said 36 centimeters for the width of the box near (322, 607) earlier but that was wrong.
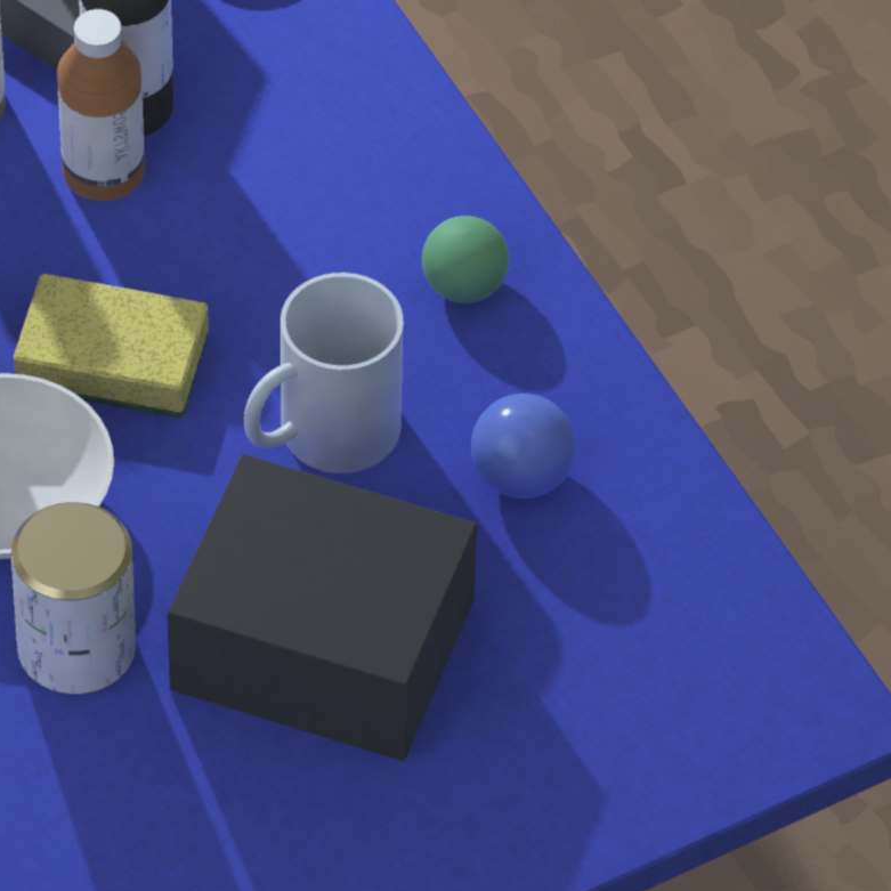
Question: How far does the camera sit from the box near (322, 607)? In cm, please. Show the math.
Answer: True size ≈ 17.4 cm
Edge pixels: (190, 565), (453, 646)
Apparent size = √((453 - 190)² + (646 - 565)²) = 275 px
Focal length ≈ 6080 px
Distance = focal length · true size / apparent size = 6080 · 17.4 / 275 = 384.7 cm
